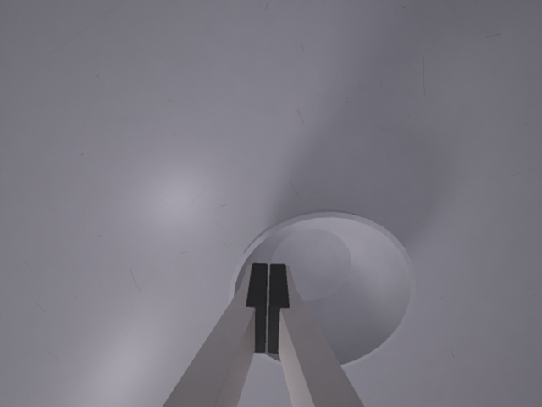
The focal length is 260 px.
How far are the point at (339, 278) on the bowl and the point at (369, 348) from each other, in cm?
4.7
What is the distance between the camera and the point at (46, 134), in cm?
16
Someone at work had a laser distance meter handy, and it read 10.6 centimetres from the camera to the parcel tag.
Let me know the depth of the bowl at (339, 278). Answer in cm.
19.2
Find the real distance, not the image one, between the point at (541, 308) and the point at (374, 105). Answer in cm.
21.8
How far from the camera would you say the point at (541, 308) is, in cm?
21.1
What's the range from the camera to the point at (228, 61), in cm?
15.1
